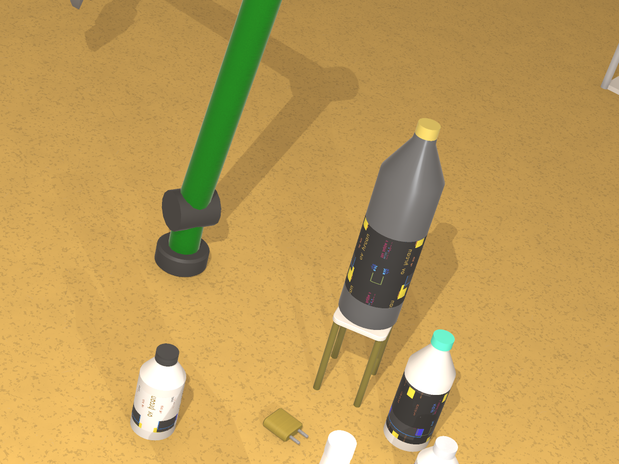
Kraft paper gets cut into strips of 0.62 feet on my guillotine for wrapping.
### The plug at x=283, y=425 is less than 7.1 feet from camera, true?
yes

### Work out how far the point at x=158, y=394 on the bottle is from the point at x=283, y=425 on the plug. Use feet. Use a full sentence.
Going straight from the point at x=158, y=394 on the bottle to the point at x=283, y=425 on the plug covers 0.7 feet.

